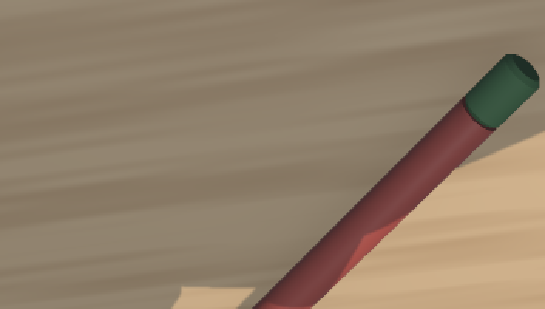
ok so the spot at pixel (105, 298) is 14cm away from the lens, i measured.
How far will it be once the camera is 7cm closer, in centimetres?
7
